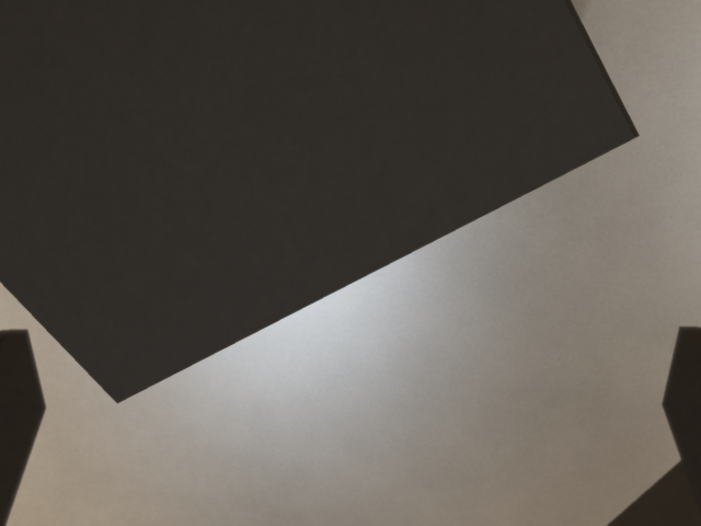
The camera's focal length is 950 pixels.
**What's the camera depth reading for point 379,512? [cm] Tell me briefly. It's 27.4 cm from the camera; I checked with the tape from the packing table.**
27.4 cm.

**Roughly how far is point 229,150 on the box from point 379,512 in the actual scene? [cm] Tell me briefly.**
Straight line: 15.4 cm.

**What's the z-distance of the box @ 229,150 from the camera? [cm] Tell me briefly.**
15.3 cm from the camera.

